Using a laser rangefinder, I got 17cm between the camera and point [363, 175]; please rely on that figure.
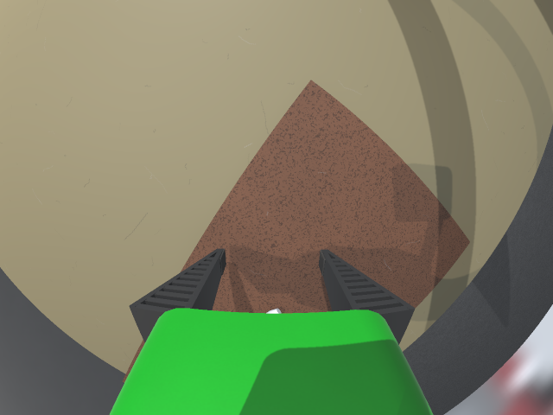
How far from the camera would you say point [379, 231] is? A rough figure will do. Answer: approx. 19cm
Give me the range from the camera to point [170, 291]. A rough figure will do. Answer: approx. 11cm
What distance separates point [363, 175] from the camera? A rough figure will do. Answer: 17cm
